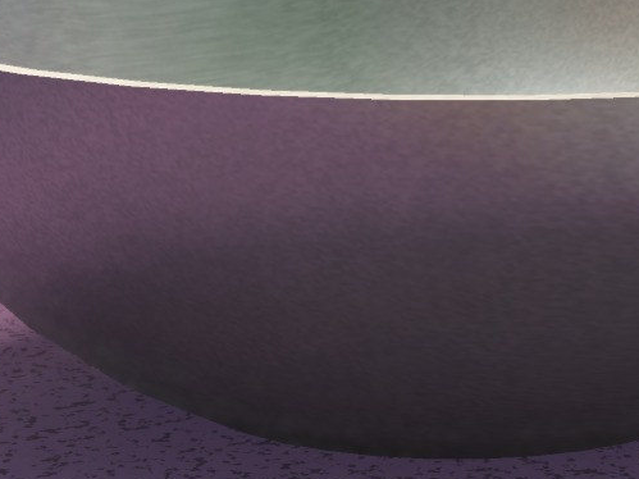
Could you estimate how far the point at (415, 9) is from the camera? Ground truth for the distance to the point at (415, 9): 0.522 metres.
0.522 metres
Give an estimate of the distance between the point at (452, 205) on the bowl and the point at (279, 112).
0.023 metres
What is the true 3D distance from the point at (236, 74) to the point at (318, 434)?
0.121 metres
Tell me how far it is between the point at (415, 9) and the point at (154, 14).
0.045 metres
